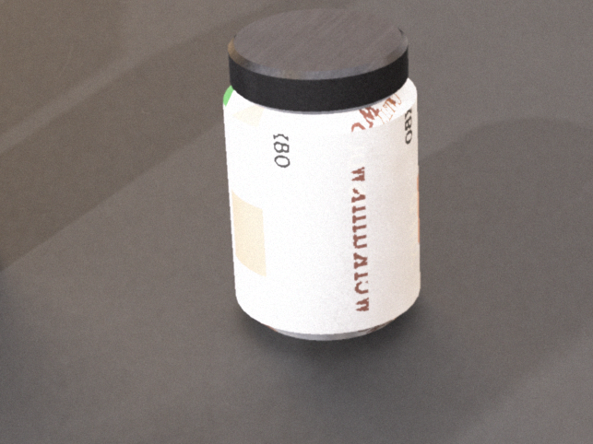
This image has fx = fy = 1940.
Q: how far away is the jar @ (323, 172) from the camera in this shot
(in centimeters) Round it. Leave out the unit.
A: 62
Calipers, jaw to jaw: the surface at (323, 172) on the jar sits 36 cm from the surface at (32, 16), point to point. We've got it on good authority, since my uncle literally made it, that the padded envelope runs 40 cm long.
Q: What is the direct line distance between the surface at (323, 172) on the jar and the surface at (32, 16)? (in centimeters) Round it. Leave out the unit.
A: 36
